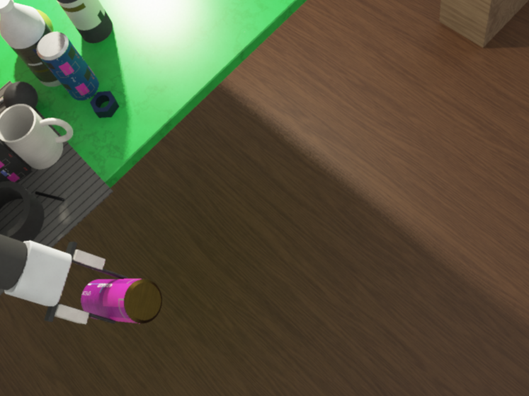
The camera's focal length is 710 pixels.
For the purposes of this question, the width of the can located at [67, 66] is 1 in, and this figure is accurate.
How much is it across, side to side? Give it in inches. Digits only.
1

